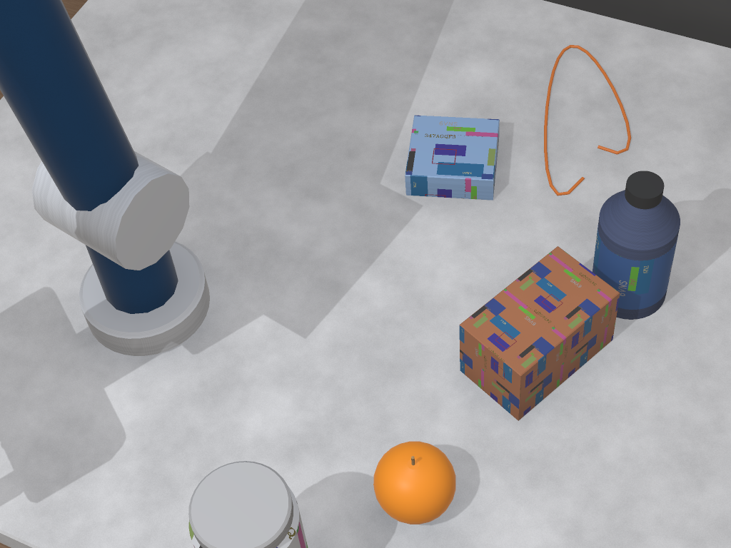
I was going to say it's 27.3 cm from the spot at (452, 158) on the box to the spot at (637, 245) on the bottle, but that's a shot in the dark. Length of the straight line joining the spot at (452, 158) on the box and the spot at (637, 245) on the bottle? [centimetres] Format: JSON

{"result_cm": 23.5}

